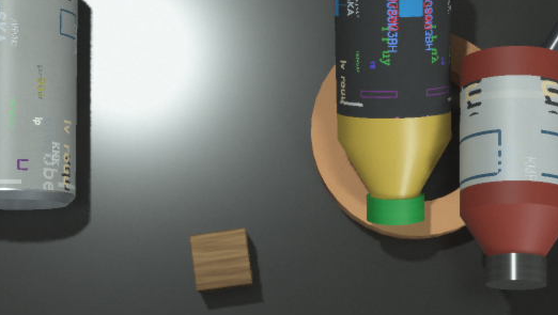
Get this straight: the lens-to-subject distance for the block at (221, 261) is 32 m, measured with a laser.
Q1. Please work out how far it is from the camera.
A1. About 32 inches, going by the photo. Is 32 m a typo?

